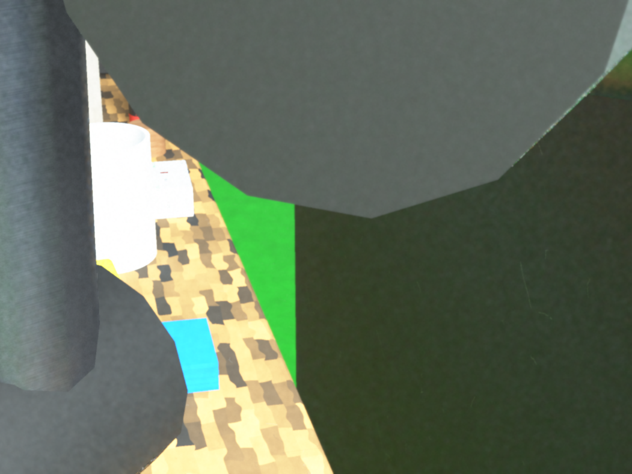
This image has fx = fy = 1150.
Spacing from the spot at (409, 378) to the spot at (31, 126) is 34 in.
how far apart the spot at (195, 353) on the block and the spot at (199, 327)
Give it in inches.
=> 1.3
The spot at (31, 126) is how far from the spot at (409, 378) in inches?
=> 34
